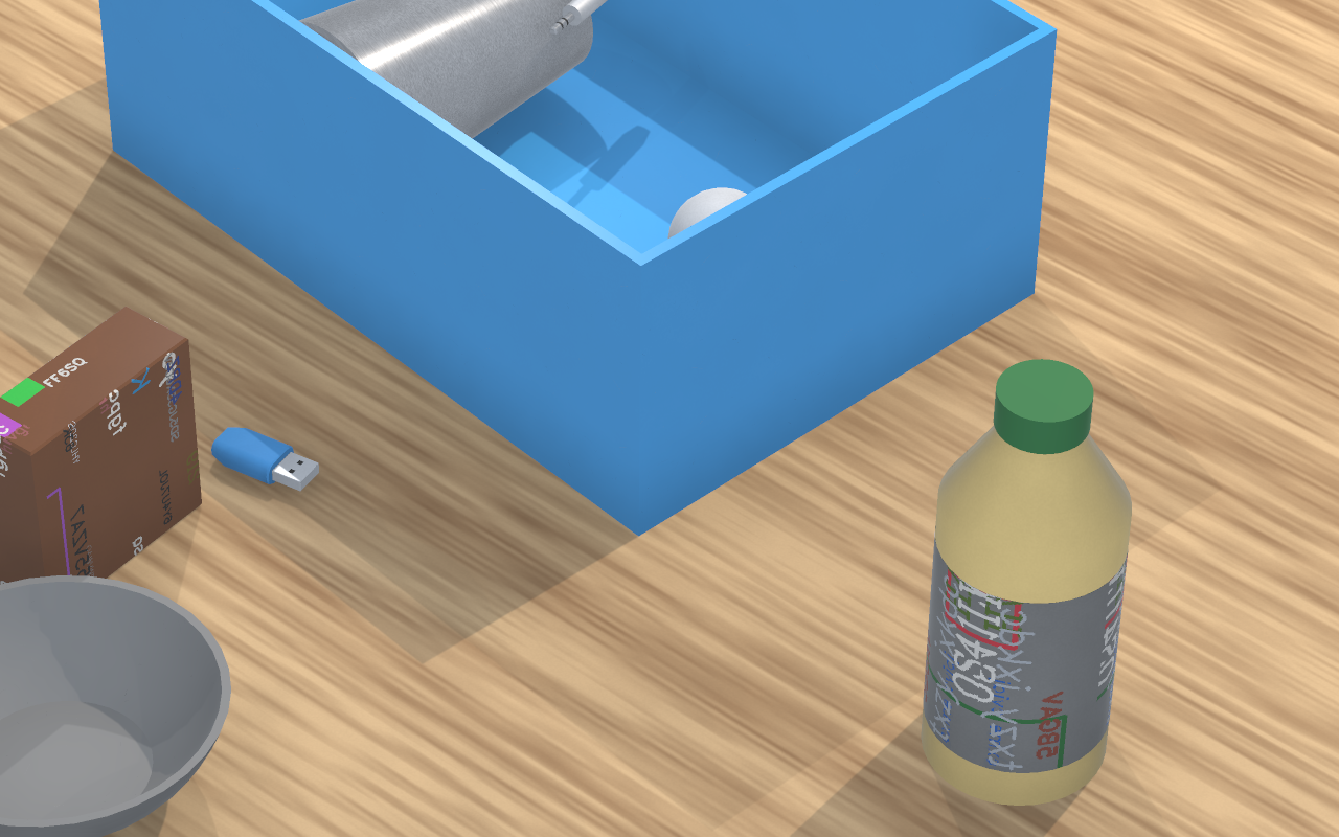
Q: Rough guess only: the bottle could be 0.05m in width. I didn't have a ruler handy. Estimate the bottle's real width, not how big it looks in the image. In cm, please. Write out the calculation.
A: Distance from the camera ≈ 133.5 cm
Opposite edges: (932, 574), (1122, 589)
Apparent size = sqrt((1122 - 932)^2 + (589 - 574)^2) = 191 px
Focal length ≈ 4240 px
Actual size = distance from the camera * apparent size / focal length = 133.5 * 191 / 4240 = 6.0 cm
